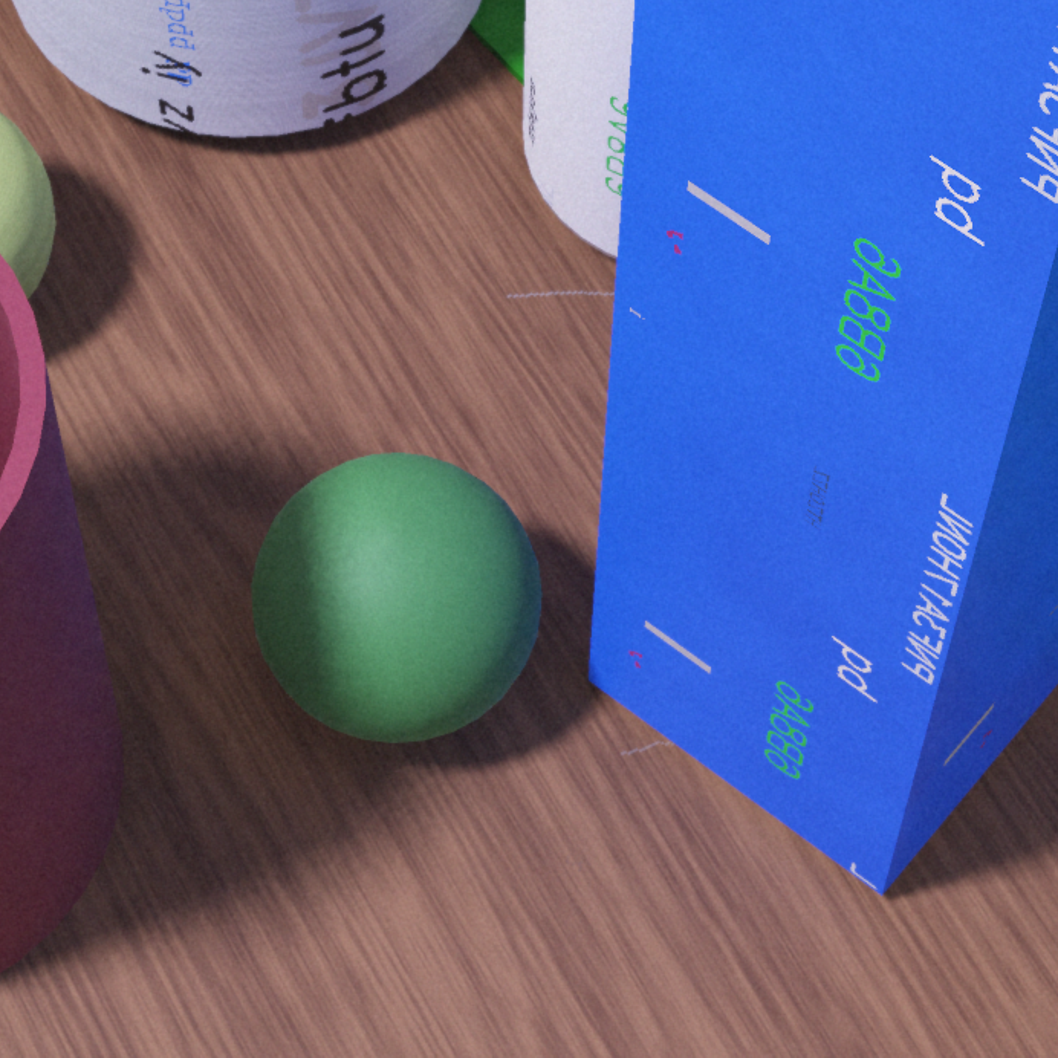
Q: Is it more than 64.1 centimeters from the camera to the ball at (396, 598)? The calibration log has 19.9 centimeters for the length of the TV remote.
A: no
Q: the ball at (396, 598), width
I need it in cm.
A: 4 centimeters
